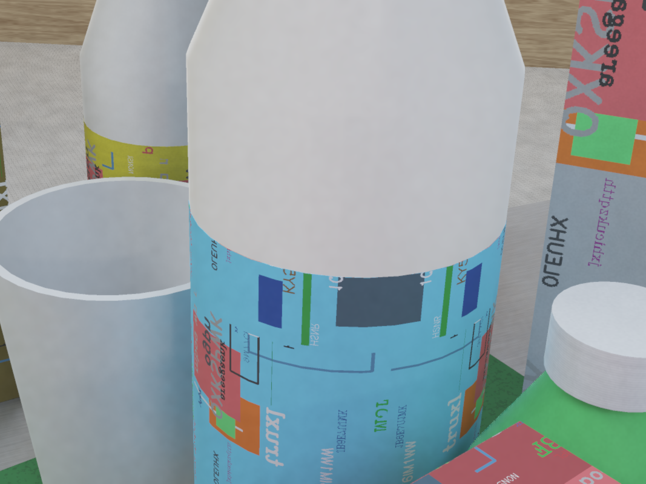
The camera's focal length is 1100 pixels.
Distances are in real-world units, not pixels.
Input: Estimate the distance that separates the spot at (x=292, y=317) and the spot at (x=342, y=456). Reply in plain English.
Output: It comes to 3.8 cm.
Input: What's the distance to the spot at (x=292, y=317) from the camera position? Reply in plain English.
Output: Depth: 23.8 cm.
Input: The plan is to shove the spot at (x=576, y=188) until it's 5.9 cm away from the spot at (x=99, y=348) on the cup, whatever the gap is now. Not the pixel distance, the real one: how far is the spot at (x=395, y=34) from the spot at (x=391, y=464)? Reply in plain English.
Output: I get 10.2 cm.
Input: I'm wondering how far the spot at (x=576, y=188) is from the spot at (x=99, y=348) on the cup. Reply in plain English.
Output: It's about 14.7 cm.
